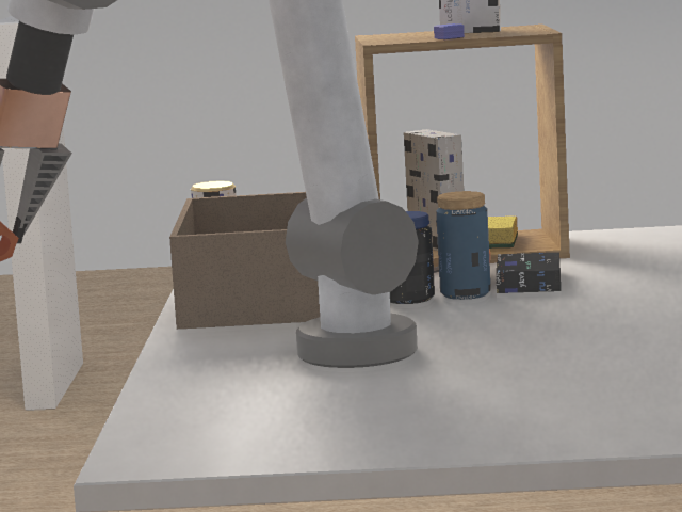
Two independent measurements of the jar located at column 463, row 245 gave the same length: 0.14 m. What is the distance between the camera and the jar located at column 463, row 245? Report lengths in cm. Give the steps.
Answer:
Actual size ≈ 14.0 cm (as stated)
Opposite edges: (460, 191), (465, 299)
Size in the image = √((465 − 460)² + (299 − 191)²) = 108 px
Focal length ≈ 1990 px
Depth = focal length × actual size / size in the image = 1990 × 14.0 / 108 = 258.0 cm
